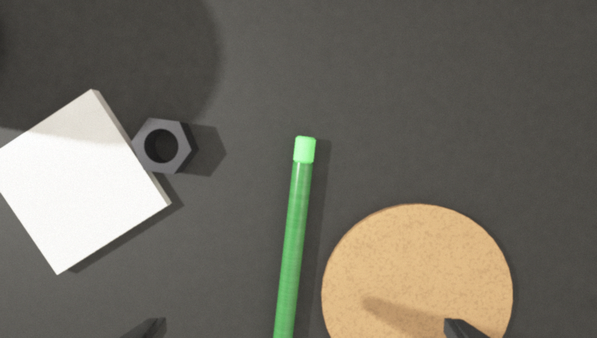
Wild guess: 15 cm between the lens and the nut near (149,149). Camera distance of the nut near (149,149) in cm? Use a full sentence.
The range from the camera to the nut near (149,149) is 17.9 cm.
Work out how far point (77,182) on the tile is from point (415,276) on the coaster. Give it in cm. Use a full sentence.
Taking depth into account, point (77,182) on the tile and point (415,276) on the coaster are 18 cm apart.
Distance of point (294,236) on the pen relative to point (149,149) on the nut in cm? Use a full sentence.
Measured in 3D, the distance from point (149,149) on the nut to point (294,236) on the pen is 8.5 cm.
